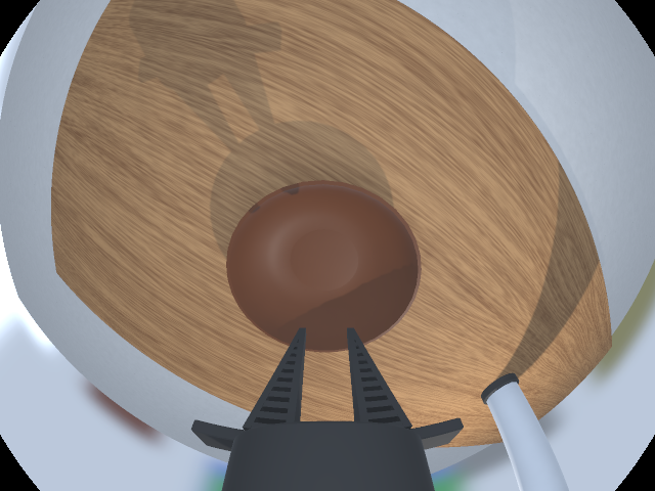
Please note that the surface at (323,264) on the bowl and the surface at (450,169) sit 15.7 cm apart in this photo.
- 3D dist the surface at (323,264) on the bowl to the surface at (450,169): 15.7 cm.
